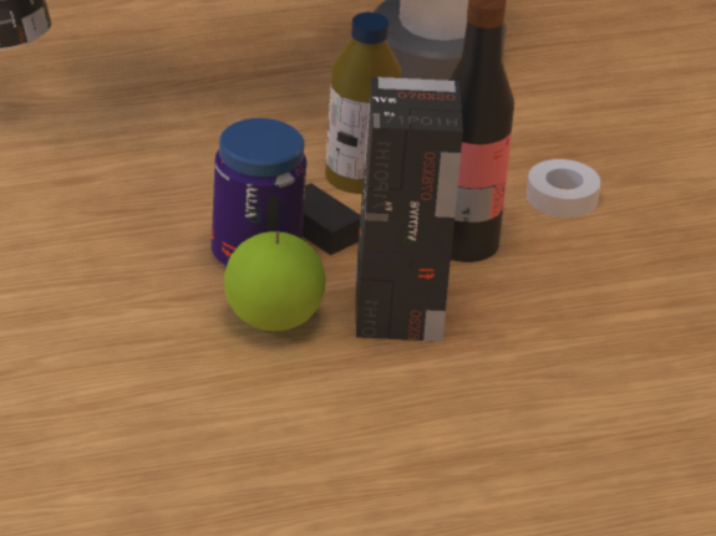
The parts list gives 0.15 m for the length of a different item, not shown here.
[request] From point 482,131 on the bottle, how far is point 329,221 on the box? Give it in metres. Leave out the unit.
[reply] 0.16
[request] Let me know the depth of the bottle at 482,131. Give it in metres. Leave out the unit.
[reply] 2.49
